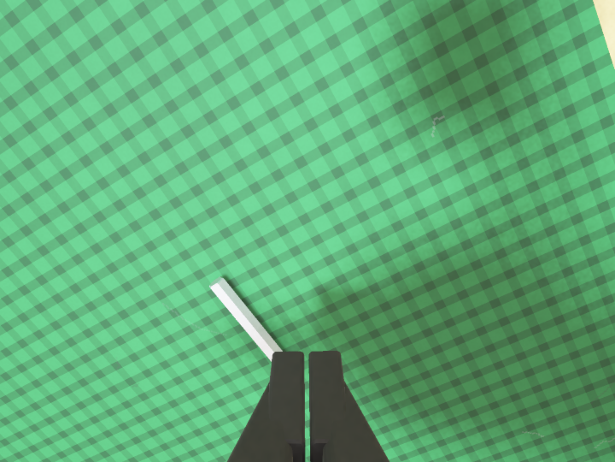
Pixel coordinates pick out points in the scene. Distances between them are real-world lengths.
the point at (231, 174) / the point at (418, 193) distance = 5.7 centimeters.
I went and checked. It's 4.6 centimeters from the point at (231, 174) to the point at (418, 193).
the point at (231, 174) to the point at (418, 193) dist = 4.6 centimeters.
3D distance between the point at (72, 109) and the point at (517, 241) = 11.2 centimeters.
